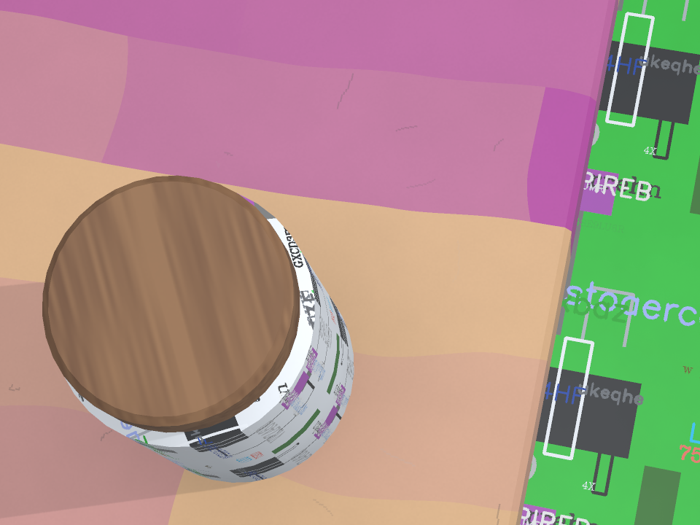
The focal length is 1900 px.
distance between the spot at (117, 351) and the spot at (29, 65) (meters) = 0.165
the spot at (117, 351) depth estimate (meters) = 0.446
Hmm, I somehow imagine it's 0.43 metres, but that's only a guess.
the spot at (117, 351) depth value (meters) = 0.446
